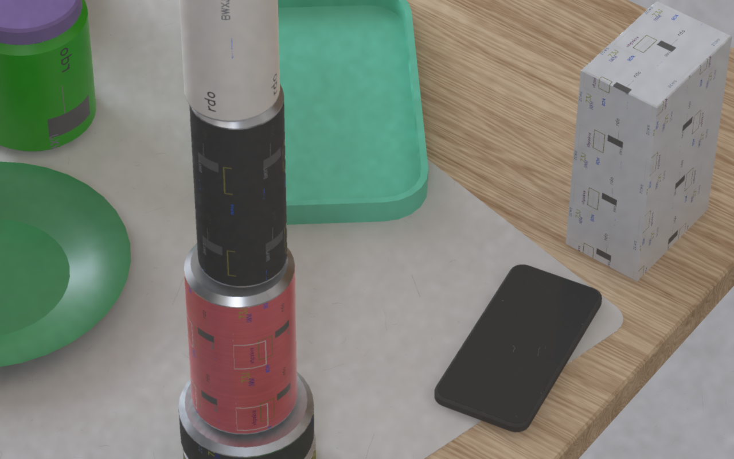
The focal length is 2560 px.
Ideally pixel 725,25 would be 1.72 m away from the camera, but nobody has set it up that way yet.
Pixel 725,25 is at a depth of 3.16 m.
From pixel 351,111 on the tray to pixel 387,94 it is 0.03 m.
